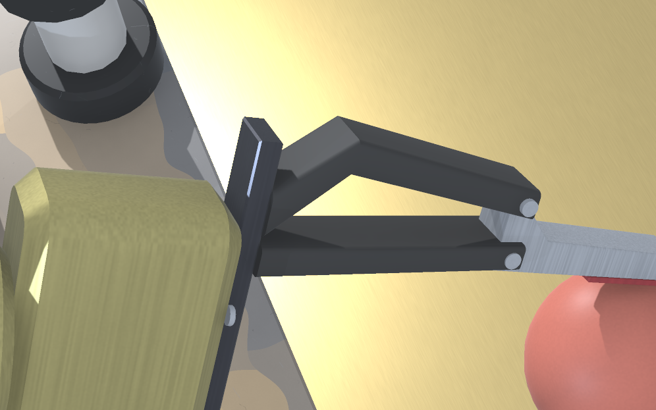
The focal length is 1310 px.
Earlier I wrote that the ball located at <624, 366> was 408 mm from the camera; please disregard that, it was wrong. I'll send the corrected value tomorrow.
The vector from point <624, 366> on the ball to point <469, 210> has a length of 1345 mm.
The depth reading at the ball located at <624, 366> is 351 mm.
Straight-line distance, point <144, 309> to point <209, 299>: 15 mm.
